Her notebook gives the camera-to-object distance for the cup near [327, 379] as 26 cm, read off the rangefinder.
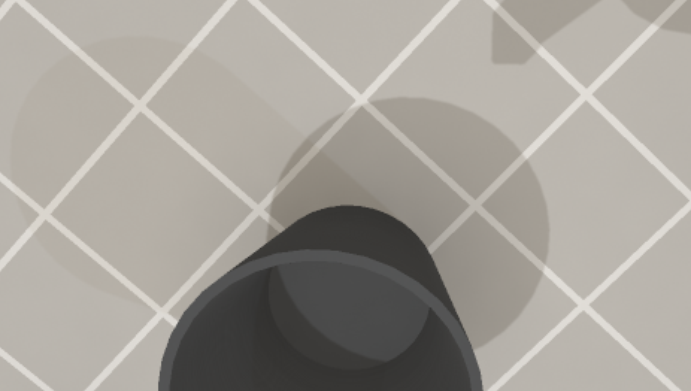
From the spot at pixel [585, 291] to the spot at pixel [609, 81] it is 5 cm.
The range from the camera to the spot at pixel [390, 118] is 25 cm.
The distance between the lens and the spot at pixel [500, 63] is 24 cm.
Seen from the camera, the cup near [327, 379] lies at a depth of 26 cm.
